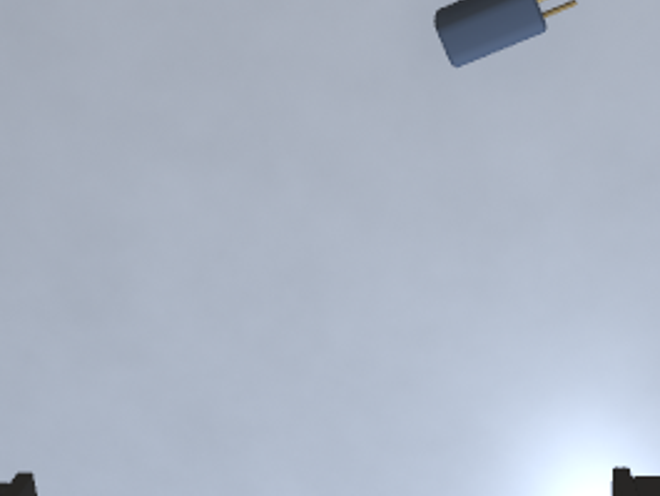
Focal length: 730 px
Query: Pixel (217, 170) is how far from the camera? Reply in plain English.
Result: The z-distance from the camera to pixel (217, 170) is 396 mm.
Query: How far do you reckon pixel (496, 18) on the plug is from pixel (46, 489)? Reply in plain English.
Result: Measured point to point, pixel (496, 18) on the plug and pixel (46, 489) are 405 mm apart.
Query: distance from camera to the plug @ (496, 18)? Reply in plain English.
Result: The range from the camera to the plug @ (496, 18) is 300 mm.
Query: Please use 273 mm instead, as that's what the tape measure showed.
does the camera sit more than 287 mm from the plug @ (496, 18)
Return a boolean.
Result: false
